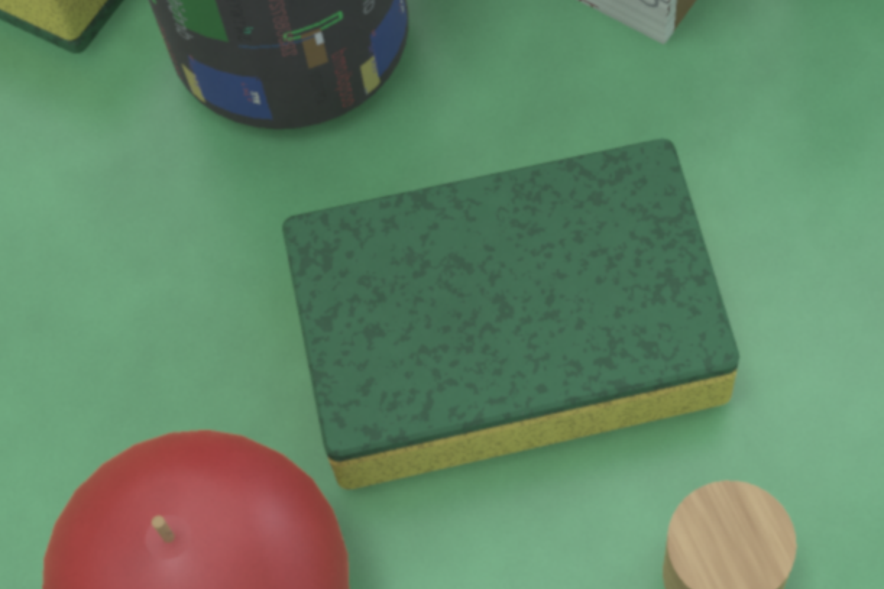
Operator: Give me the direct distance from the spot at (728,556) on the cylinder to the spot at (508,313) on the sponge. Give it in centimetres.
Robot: 8.1 cm
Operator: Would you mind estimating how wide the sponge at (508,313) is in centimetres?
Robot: 7 cm
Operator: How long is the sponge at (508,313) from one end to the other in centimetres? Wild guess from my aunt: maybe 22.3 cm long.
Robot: 10.2 cm
